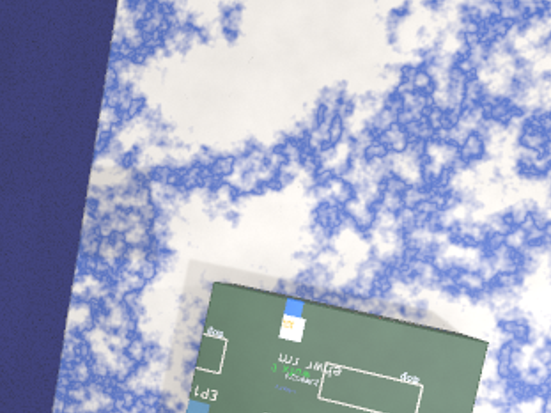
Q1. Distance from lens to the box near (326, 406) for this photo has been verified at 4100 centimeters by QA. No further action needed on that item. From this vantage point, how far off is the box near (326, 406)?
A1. I think there's been a mix-up: it looks like 33 centimeters, not 4100 centimeters.

